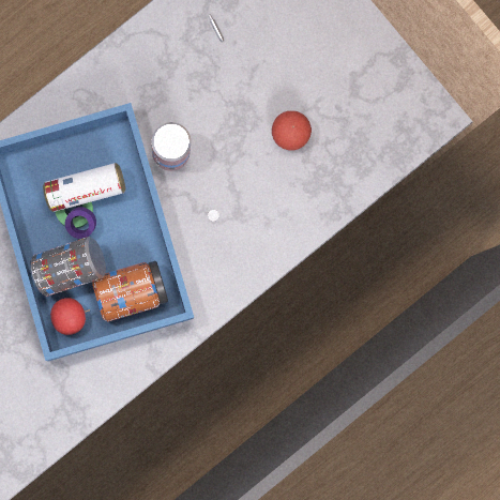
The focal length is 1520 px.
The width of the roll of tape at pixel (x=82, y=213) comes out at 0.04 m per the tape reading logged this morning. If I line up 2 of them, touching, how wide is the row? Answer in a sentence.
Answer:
Going by the figure you gave, it's 0.08 m.
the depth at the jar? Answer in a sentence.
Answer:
The depth is 1.85 m.
